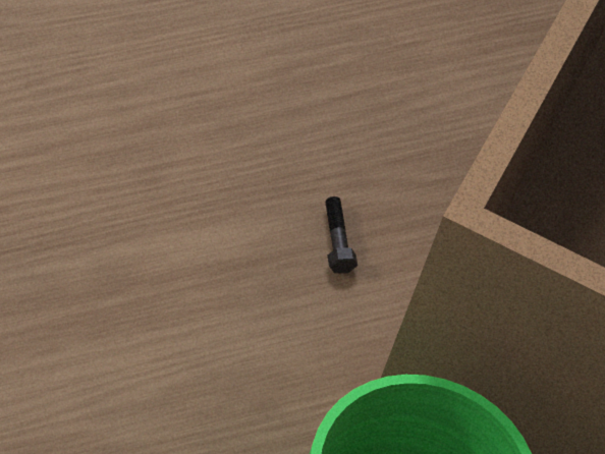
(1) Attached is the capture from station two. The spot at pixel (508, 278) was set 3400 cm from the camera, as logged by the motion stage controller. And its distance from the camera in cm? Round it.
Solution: 3400 cm can't be right. It looks like about 51 cm.
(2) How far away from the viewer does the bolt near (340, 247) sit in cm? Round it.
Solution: It's roughly 63 cm from the lens.
